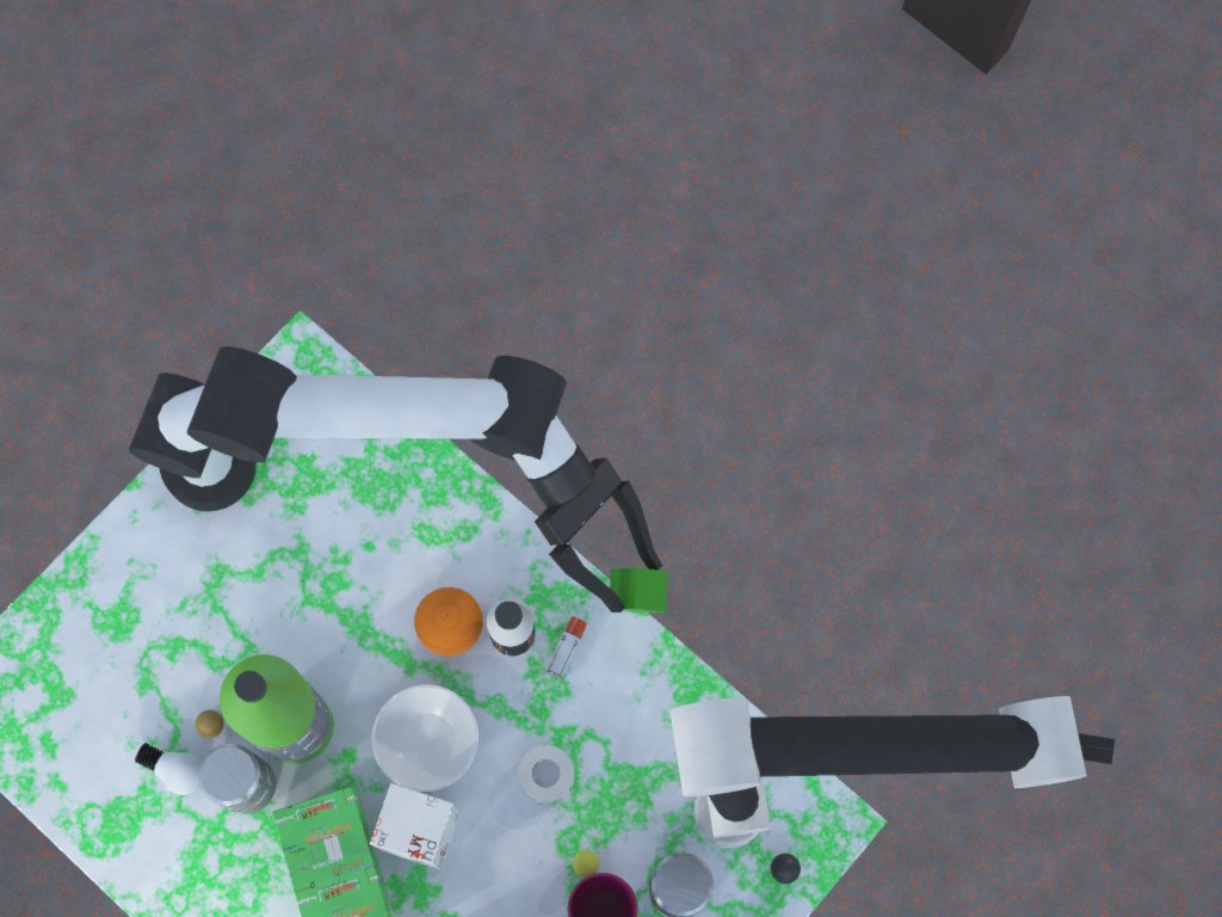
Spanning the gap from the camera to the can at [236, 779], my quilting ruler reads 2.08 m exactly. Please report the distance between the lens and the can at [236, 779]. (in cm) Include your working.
Depth ≈ 208.0 cm (your figure)
Answer: 208.0 cm
